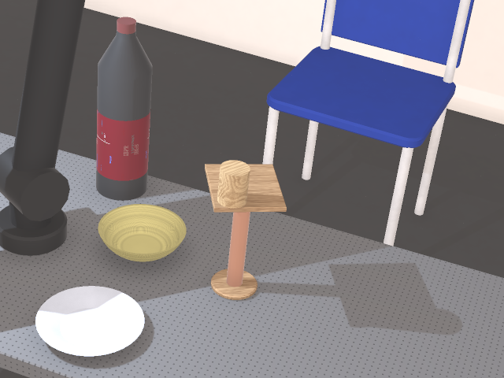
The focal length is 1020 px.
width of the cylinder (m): 0.04
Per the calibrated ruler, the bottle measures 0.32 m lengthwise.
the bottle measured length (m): 0.32
